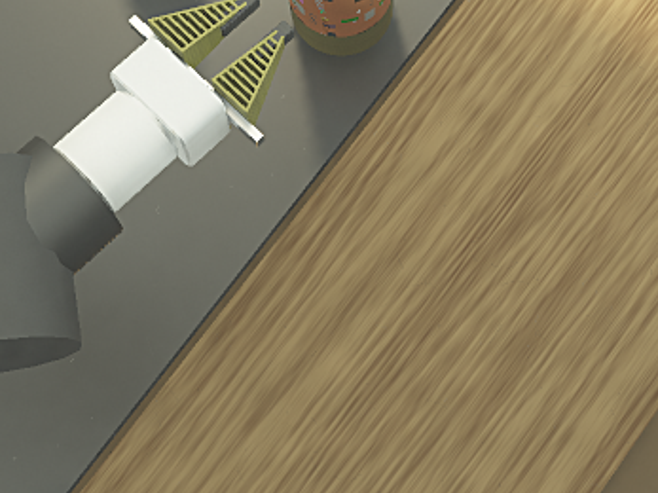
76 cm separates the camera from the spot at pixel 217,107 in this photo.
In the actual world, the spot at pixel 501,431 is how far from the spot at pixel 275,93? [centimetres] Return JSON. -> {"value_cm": 65.5}
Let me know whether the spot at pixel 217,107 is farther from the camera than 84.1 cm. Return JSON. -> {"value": false}
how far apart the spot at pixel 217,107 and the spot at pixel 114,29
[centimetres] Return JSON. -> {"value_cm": 25.9}
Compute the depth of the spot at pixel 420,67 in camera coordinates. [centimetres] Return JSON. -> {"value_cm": 163.1}
